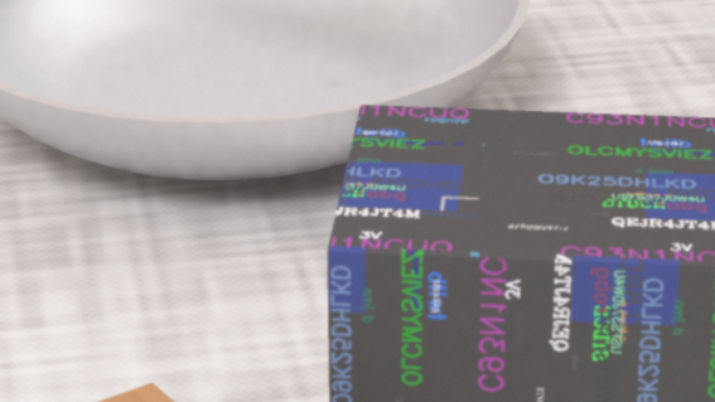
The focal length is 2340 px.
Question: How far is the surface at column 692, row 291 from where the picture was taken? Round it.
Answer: Around 47 cm.

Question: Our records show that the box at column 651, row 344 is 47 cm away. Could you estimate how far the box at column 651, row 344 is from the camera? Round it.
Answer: 47 cm.

